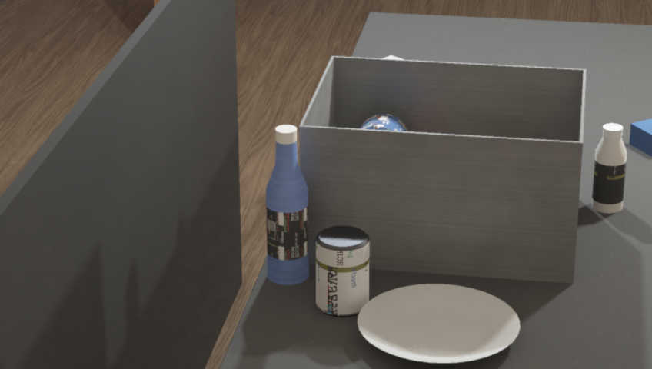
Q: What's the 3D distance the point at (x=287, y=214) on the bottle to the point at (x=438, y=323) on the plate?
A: Looks like 0.27 metres.
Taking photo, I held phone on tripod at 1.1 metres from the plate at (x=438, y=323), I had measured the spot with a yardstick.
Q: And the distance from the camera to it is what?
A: From what you told me, 1.1 metres.
